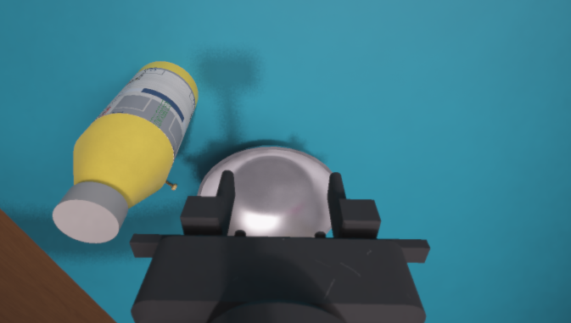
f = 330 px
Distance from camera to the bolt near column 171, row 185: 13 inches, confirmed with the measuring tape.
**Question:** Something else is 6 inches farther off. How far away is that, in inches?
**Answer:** 19

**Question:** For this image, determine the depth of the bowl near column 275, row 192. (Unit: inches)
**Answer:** 13

